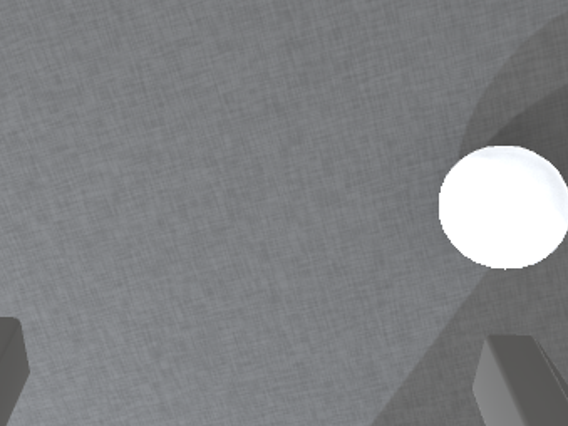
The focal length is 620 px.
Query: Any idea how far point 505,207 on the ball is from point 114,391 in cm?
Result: 27.7 centimetres
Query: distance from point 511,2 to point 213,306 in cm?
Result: 25.3 centimetres
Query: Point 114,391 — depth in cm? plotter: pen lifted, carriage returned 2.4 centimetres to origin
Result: 42.1 centimetres
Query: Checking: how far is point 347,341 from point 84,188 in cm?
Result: 19.3 centimetres
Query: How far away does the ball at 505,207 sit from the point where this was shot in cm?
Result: 31.3 centimetres
